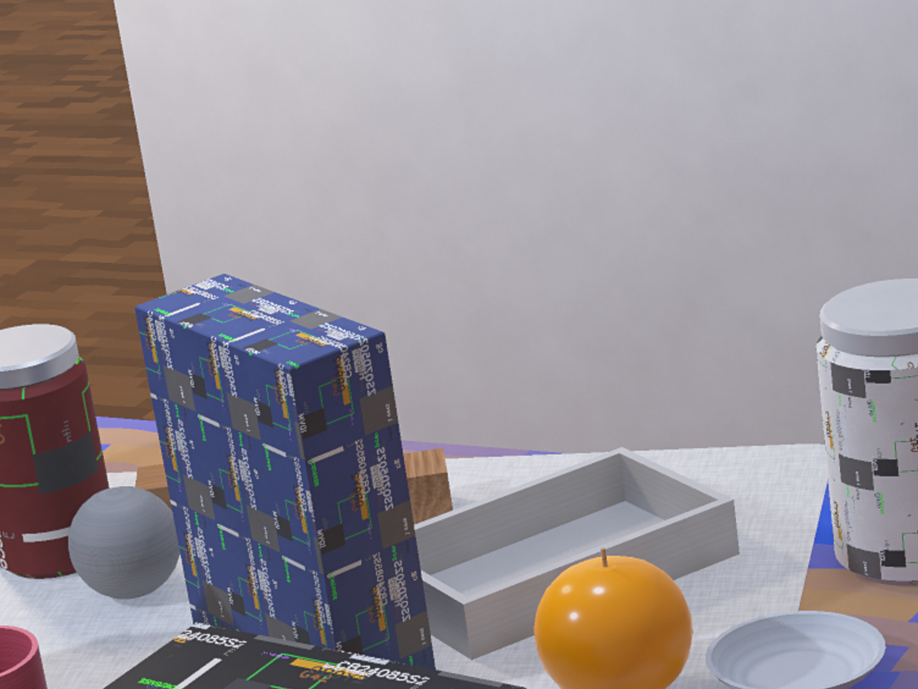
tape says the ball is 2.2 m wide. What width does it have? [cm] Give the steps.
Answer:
2.2 m can't be right, so I'll go by the picture.
Depth ≈ 177.8 cm
Edge pixels: (69, 553), (175, 532)
Size in the image = √((175 − 69)² + (553 − 532)²) = 108 px
Focal length ≈ 3050 px
Real size = depth × size in the image ÷ focal length = 177.8 × 108 ÷ 3050 = 6.3 cm
